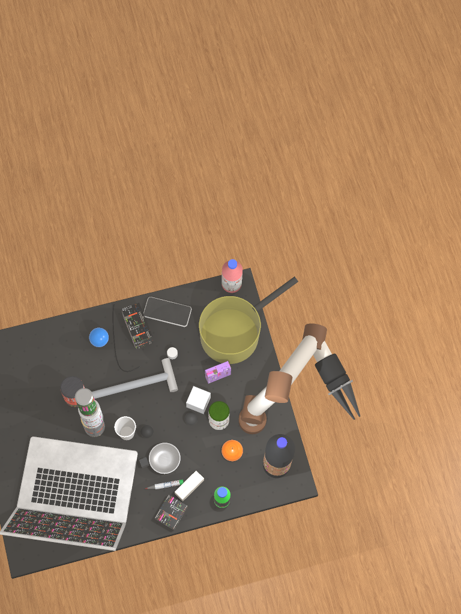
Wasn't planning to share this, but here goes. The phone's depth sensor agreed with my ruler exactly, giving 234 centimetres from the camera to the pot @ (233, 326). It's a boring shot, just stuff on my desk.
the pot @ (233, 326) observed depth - 234 centimetres
